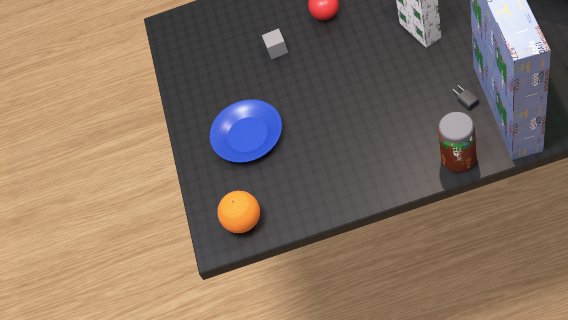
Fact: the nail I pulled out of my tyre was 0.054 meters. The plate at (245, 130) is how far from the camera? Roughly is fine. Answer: Roughly 1.7 meters from the viewpoint.
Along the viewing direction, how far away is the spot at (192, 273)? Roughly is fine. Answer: Close to 2.5 meters.
